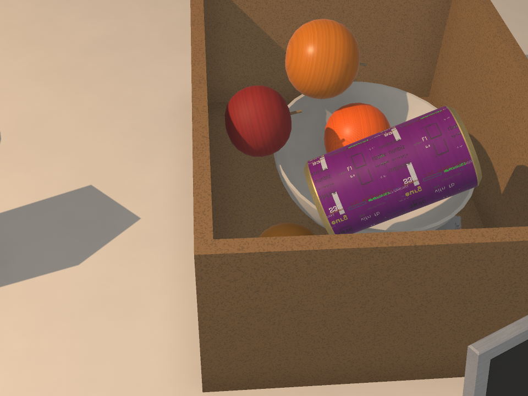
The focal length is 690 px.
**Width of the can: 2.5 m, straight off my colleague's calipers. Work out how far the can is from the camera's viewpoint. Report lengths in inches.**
19.9 inches.

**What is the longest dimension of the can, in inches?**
4.8 inches.

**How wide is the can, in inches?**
2.5 m can't be right. It looks like about 2.5 inches.

